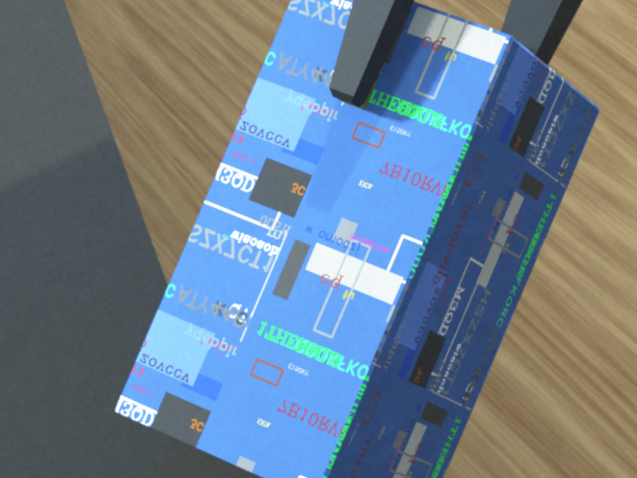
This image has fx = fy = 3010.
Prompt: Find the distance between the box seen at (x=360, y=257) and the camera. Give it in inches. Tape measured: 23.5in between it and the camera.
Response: 23.5in

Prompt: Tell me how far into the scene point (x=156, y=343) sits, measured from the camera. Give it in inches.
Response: around 24in

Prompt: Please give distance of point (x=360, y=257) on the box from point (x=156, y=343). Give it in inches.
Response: around 1.8in

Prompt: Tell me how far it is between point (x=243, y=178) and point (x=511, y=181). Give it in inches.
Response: around 2.2in

